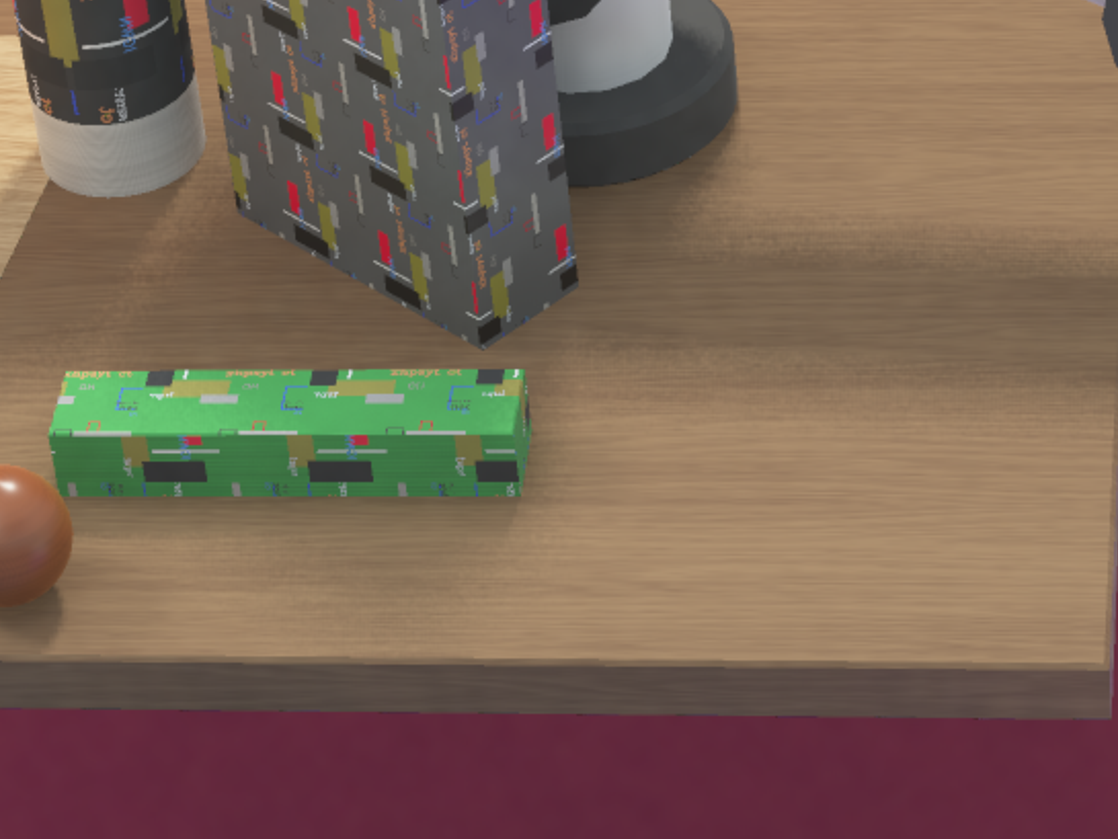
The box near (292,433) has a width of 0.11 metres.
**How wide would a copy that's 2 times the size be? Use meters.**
0.22 metres

